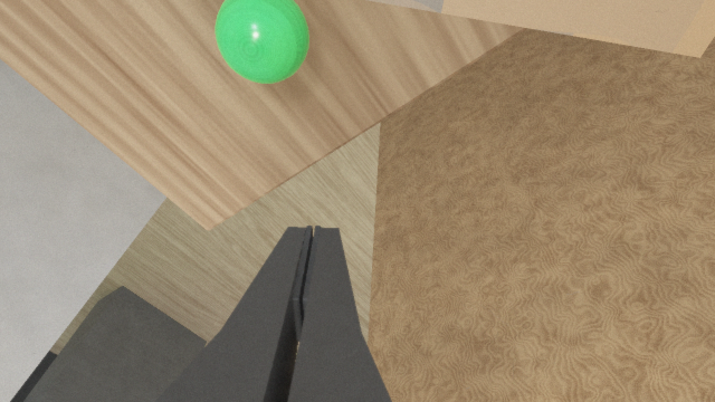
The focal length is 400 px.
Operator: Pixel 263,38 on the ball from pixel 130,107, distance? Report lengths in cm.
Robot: 11.2
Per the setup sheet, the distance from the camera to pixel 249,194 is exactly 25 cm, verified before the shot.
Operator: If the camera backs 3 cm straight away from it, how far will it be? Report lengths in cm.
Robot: 28
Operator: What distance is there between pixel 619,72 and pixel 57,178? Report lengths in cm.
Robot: 63.1
